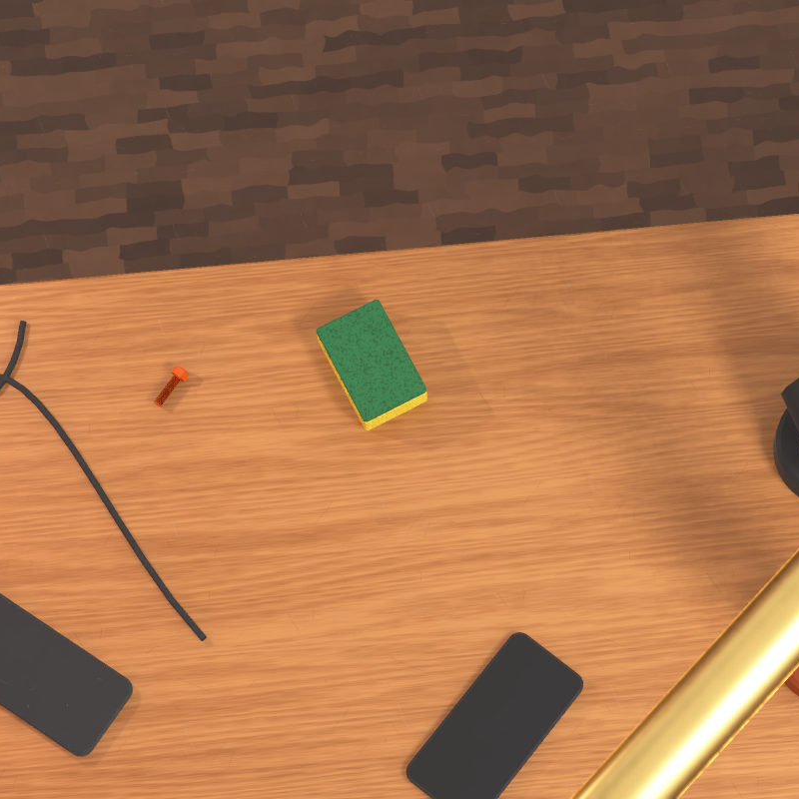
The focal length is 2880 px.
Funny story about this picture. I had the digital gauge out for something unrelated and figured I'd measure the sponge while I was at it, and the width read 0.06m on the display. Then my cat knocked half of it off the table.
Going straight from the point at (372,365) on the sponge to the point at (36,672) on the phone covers 0.37m.
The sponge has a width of 0.06m.
